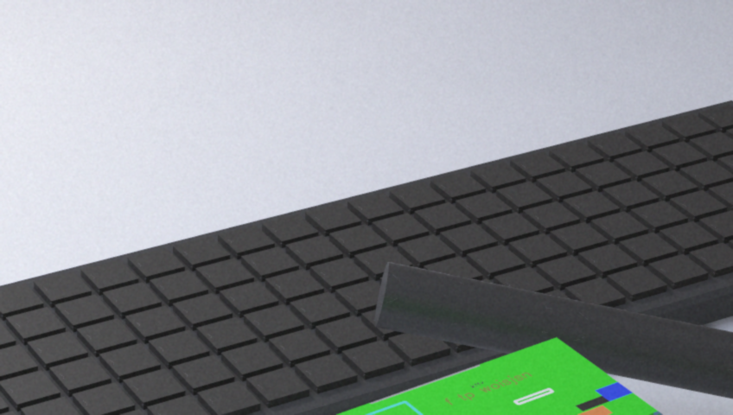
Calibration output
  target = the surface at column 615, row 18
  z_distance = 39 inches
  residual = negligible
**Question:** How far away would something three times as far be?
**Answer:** 117 inches.

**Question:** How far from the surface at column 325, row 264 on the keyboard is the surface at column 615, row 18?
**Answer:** Roughly 9.9 inches.

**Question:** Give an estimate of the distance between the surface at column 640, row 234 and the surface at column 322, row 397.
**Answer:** Roughly 5.6 inches.

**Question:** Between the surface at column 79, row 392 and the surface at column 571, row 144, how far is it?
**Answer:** Roughly 8.7 inches.

